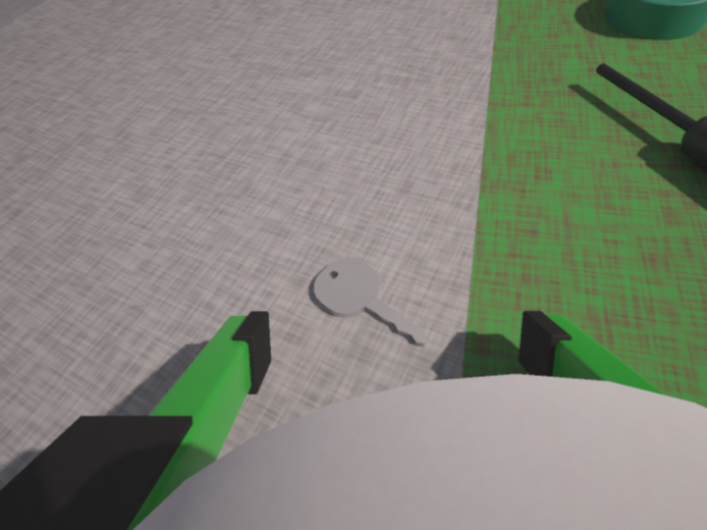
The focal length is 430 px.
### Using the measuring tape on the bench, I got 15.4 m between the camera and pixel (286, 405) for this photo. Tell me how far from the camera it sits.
I think there's been a mix-up: it looks like 15.4 cm, not 15.4 m.

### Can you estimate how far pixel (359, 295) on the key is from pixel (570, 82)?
about 18 cm

